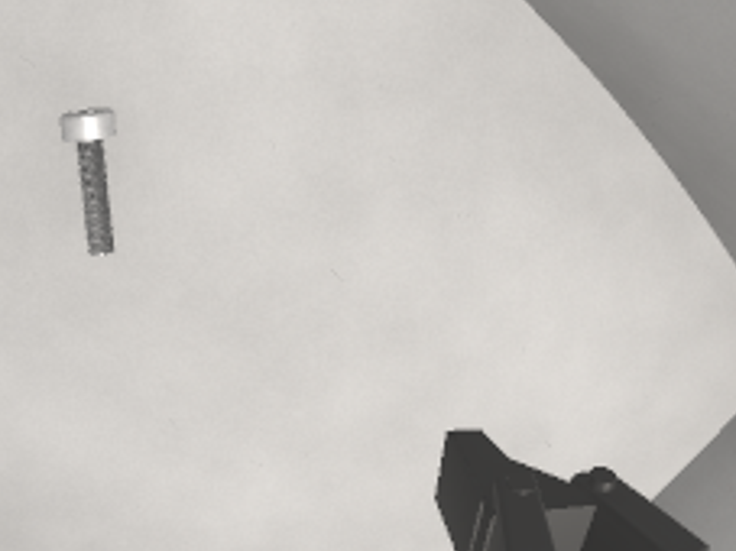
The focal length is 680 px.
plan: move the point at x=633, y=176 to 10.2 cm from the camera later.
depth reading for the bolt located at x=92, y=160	11 cm
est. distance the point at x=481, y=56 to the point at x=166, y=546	12.9 cm
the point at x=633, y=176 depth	14.1 cm
